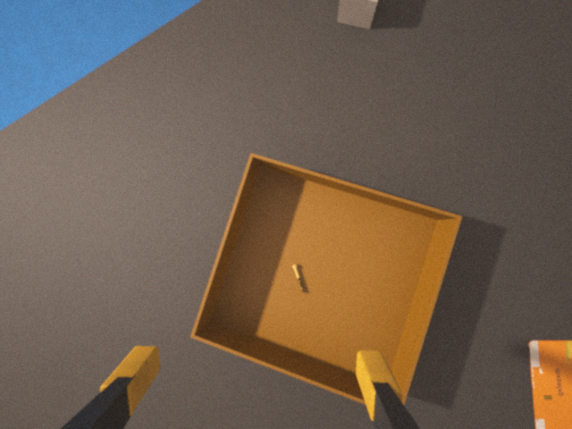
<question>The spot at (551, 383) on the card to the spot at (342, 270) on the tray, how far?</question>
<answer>19.3 cm</answer>
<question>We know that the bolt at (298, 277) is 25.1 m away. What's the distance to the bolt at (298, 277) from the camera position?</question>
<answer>I think there's been a mix-up: it looks like 25.1 cm, not 25.1 m.</answer>
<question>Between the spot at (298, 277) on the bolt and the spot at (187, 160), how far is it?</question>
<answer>15.5 cm</answer>
